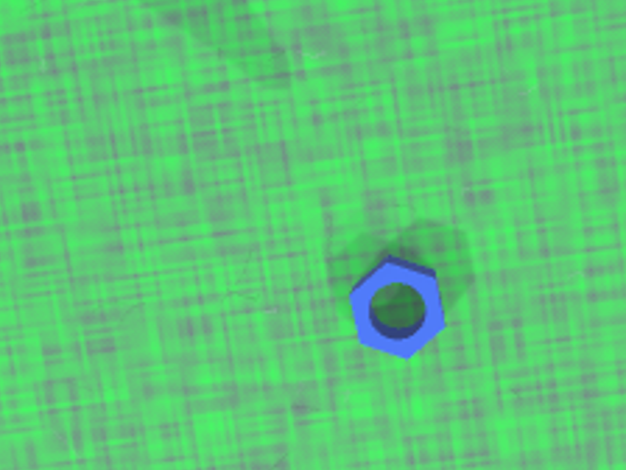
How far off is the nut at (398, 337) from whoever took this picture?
19.3 cm.

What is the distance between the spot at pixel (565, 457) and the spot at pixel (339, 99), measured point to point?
8.2 cm.

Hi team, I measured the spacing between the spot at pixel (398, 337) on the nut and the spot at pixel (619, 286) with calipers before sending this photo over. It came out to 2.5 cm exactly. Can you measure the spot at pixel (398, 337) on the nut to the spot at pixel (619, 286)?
2.5 cm.

